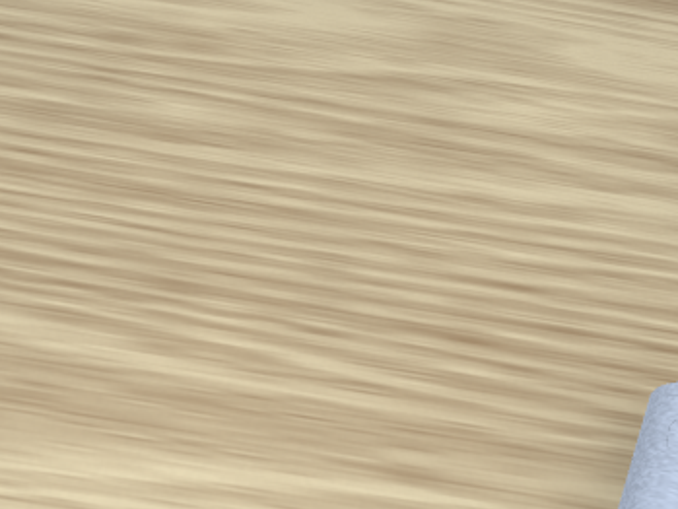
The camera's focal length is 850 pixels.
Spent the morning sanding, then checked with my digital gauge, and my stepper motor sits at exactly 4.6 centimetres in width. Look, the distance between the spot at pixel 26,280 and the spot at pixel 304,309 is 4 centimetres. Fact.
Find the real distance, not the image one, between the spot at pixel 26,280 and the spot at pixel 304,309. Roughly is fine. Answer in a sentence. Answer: It's 4 centimetres, as stated.
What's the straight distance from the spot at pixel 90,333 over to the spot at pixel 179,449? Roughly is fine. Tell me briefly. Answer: 2 centimetres
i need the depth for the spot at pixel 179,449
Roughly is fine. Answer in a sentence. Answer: The camera is 11 centimetres from the spot at pixel 179,449.
